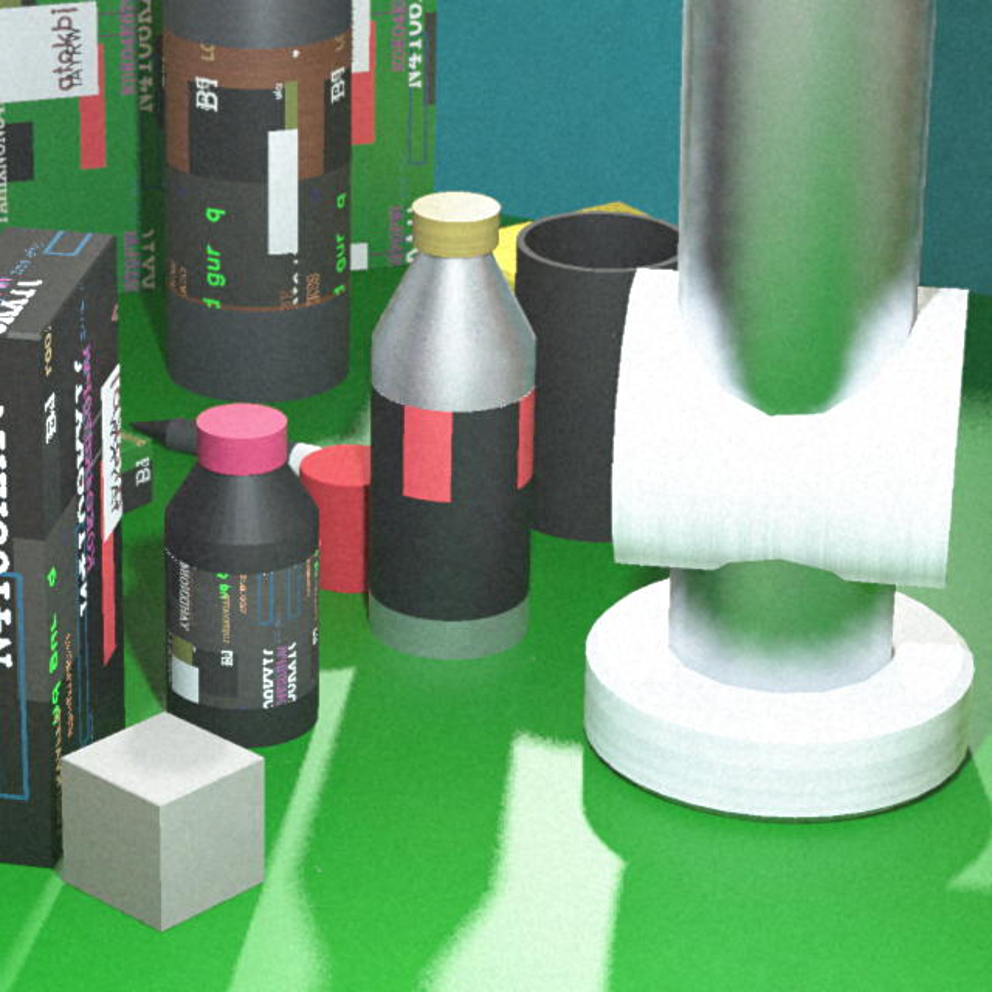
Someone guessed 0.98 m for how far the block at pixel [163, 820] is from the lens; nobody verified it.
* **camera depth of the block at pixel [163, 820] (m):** 1.21
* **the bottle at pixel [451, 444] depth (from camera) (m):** 1.37
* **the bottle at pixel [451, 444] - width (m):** 0.06
